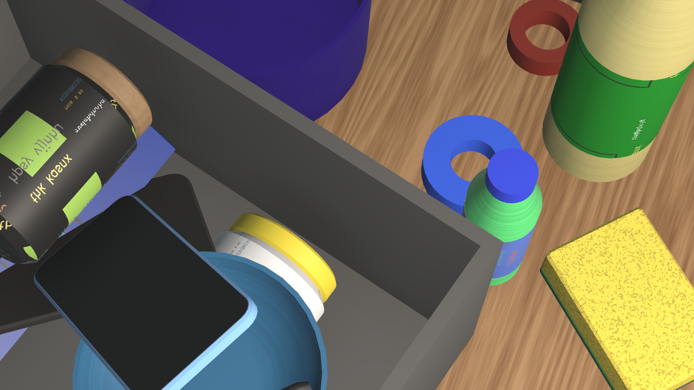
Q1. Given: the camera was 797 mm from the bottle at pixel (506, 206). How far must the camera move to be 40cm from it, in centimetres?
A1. 39.7cm

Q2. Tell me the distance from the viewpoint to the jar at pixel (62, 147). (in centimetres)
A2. about 74.9cm

